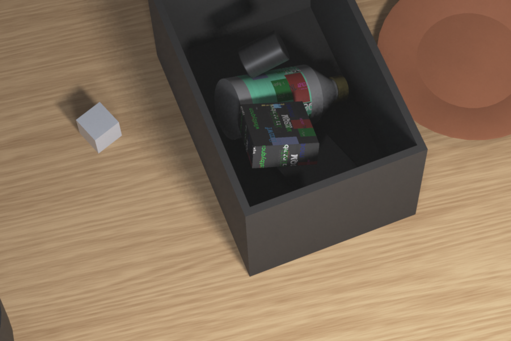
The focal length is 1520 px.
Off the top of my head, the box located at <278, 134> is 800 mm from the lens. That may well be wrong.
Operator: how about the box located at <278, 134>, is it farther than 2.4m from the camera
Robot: no
